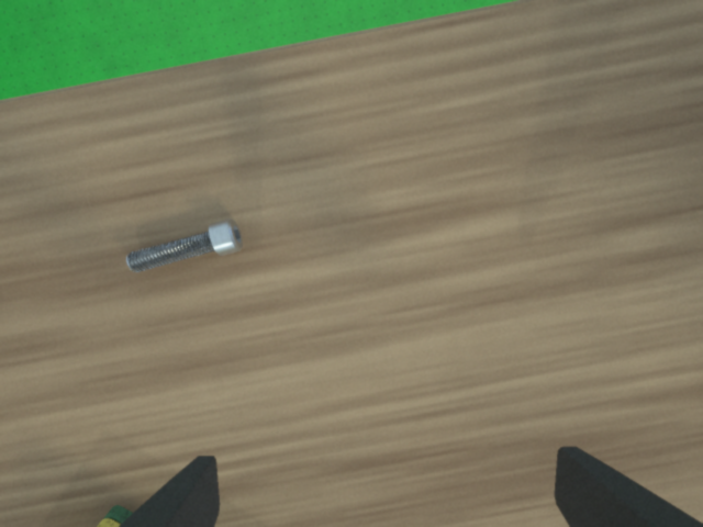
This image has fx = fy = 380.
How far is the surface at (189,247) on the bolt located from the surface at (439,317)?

Roughly 9.9 centimetres.

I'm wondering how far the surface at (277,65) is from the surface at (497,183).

Roughly 9.2 centimetres.

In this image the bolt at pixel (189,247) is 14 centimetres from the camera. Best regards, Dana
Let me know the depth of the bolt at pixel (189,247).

14 centimetres.

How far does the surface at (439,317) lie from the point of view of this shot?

Roughly 15.6 centimetres.

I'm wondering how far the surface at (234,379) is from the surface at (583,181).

Roughly 16.3 centimetres.

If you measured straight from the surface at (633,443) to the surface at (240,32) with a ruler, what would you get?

Roughly 109.9 centimetres.

